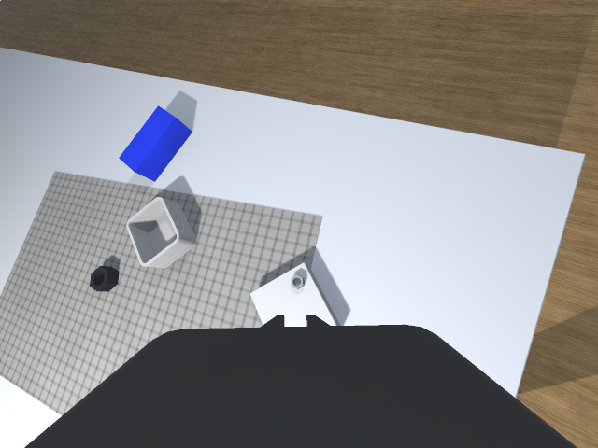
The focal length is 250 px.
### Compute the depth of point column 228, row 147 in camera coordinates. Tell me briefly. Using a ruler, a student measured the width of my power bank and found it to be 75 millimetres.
444 millimetres or so.

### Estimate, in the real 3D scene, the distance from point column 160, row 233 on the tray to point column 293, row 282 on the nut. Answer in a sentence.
That's roughly 269 millimetres.

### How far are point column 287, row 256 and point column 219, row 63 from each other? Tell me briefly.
approx 1734 millimetres

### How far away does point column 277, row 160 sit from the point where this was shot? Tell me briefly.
Roughly 410 millimetres from the viewpoint.

